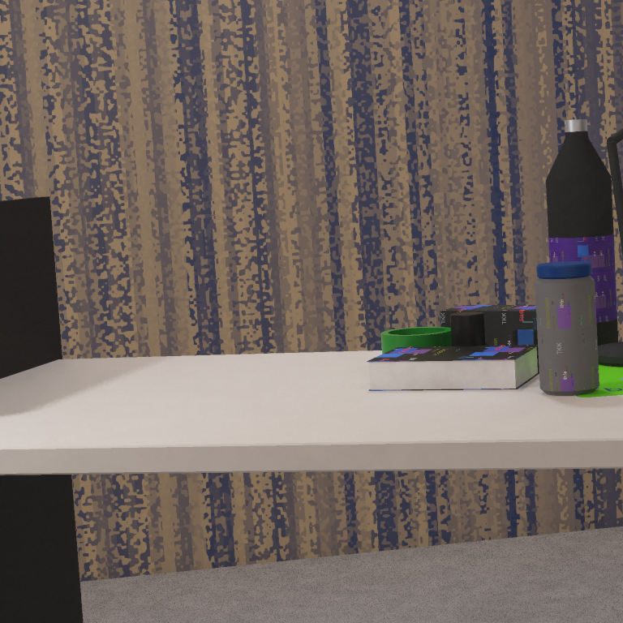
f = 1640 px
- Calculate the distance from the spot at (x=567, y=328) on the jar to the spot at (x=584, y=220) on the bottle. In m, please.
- 0.37 m
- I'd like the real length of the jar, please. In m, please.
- 0.15 m
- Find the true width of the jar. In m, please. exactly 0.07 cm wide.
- It looks closer to 0.07 m, so I'd double-check that 0.07 cm.
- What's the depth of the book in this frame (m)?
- 1.93 m
